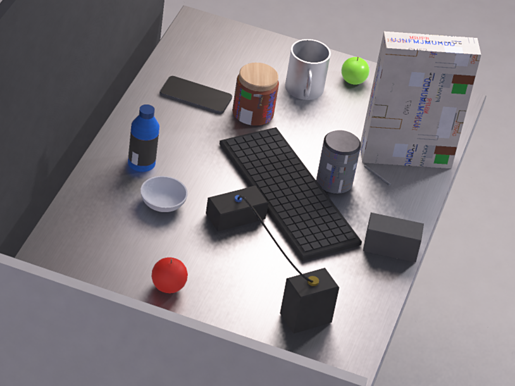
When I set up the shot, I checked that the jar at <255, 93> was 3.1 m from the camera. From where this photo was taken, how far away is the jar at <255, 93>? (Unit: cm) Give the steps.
Distance ~ 310.0 cm, as given
Answer: 310.0 cm
